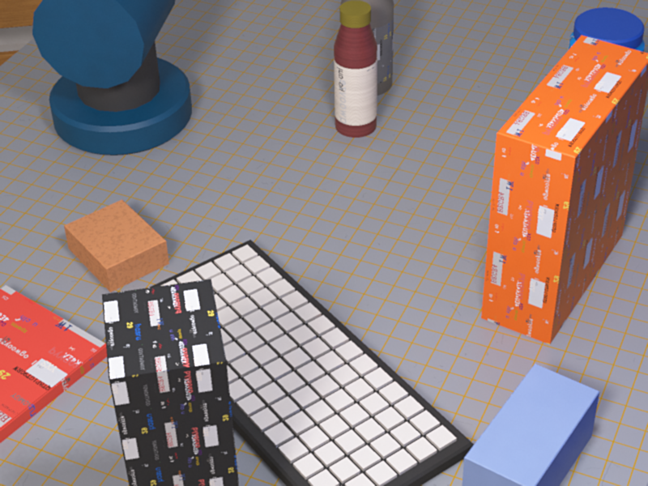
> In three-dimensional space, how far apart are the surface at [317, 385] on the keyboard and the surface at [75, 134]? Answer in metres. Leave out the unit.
0.42
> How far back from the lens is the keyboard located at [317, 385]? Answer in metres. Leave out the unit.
0.97
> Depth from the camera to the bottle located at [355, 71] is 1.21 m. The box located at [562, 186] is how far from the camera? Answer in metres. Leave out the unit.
0.93
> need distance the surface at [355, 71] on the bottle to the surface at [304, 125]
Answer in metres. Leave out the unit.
0.1
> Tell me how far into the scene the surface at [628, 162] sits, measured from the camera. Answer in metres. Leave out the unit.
1.06
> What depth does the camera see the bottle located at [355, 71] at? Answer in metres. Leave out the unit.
1.21
